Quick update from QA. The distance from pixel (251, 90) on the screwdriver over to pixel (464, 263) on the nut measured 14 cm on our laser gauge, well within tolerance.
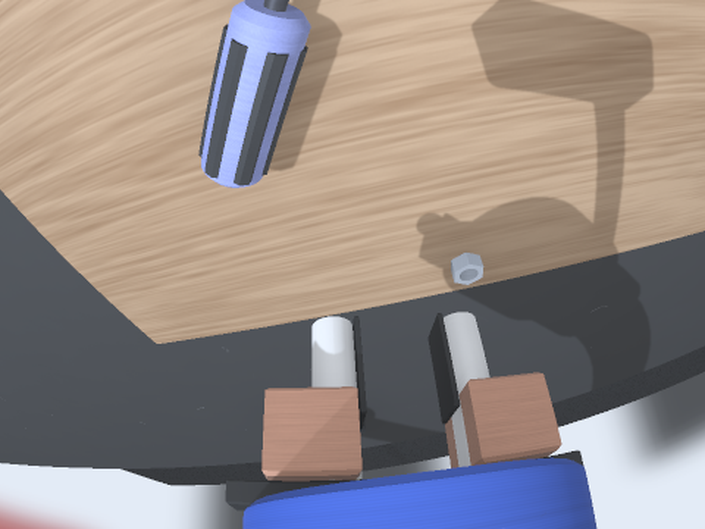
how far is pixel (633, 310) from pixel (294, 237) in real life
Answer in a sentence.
The straight-line distance between pixel (294, 237) and pixel (633, 310) is 27.4 cm.
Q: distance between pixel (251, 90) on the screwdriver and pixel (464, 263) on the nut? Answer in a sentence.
Measured point to point, pixel (251, 90) on the screwdriver and pixel (464, 263) on the nut are 14 cm apart.
